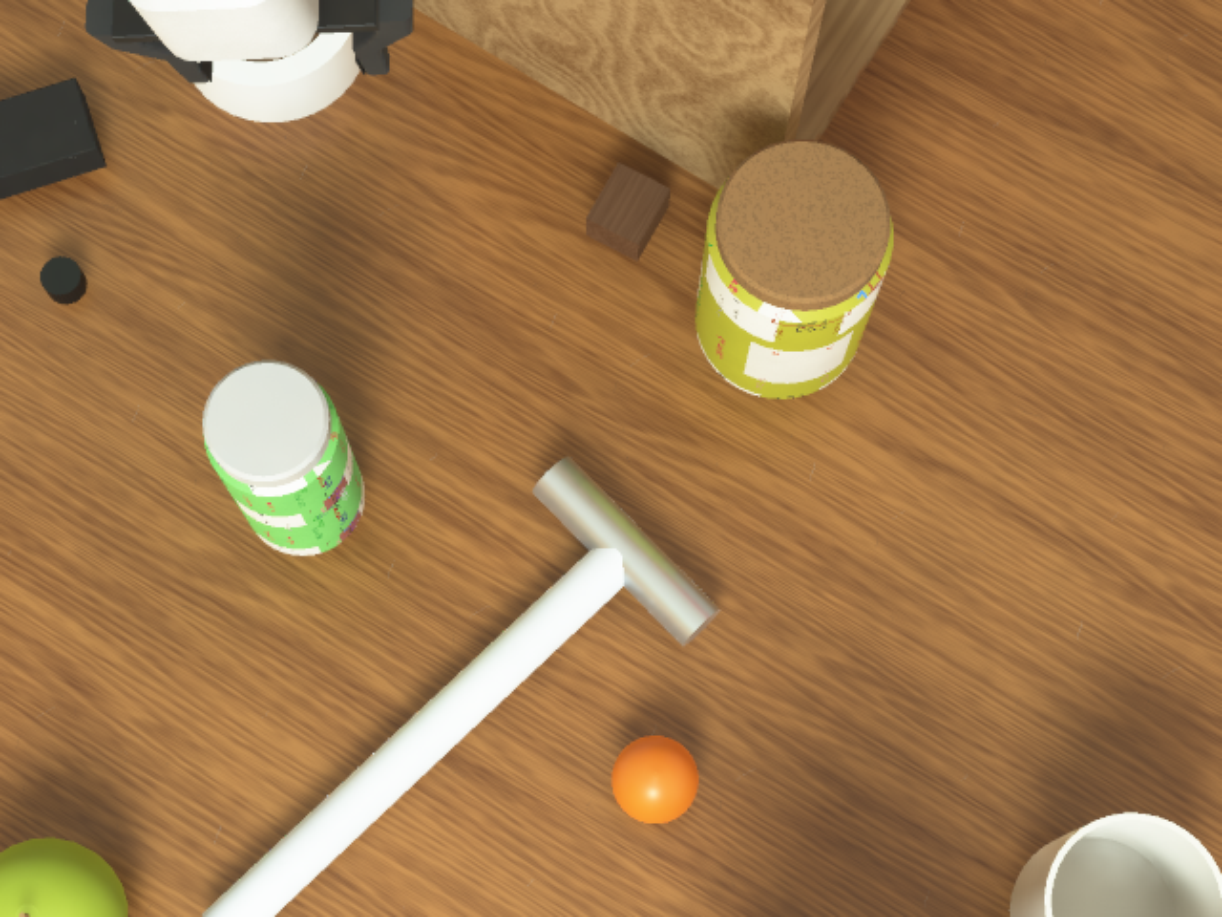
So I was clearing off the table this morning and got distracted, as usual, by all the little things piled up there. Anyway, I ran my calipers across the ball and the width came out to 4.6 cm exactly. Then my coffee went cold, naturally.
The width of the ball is 4.6 cm.
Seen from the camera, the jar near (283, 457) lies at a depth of 114 cm.
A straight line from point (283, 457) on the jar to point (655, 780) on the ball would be 26.6 cm long.
